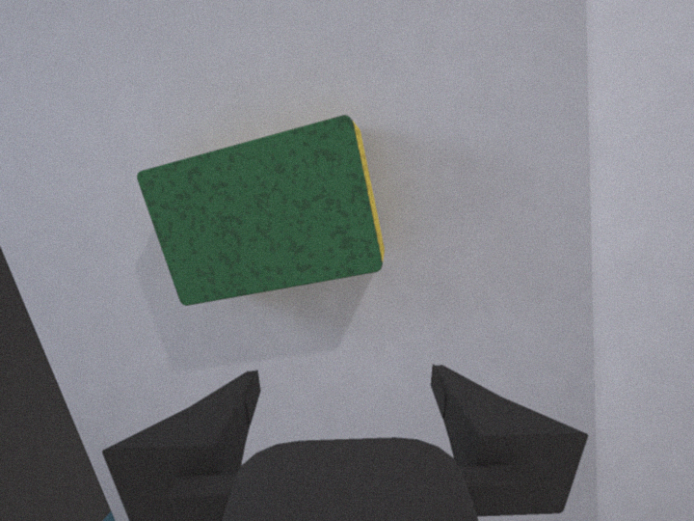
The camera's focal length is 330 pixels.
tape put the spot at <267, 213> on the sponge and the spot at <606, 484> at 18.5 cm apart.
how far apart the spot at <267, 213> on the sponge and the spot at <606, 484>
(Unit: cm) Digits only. 18.5
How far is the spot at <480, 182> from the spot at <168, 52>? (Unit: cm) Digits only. 12.9
